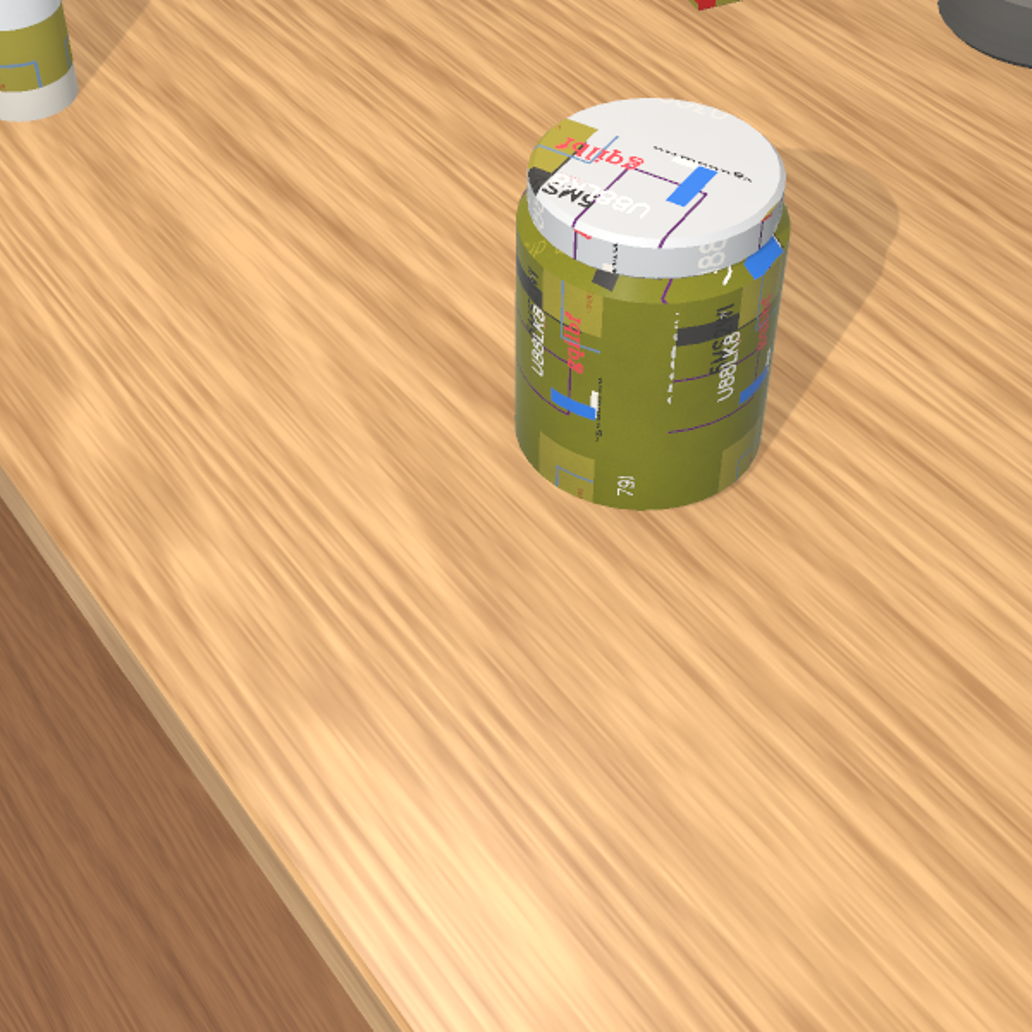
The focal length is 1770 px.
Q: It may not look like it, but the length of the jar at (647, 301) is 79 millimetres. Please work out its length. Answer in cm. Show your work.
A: Real span ≈ 7.9 cm (given)
So the length is 7.9 cm.
